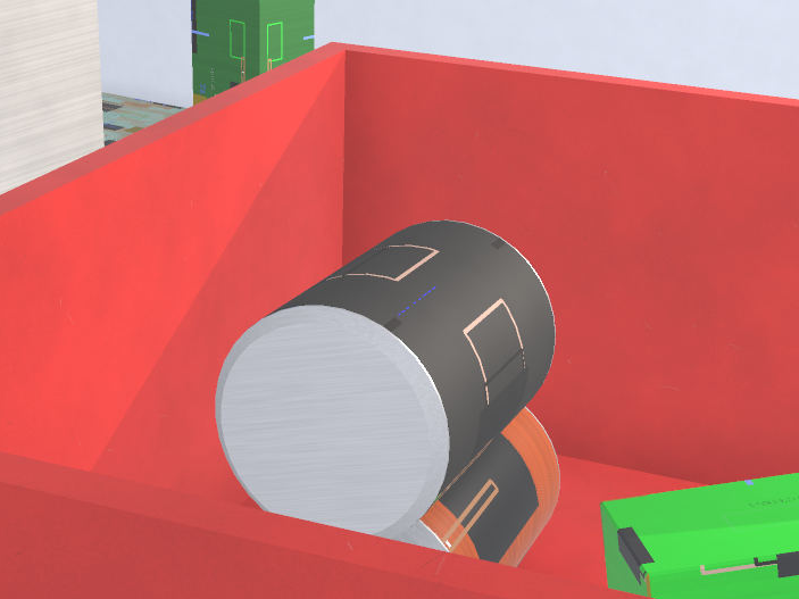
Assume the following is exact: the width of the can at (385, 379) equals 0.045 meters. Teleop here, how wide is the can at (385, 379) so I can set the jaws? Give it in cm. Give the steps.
Real span = 4.5 cm, as given
So the width is 4.5 cm.
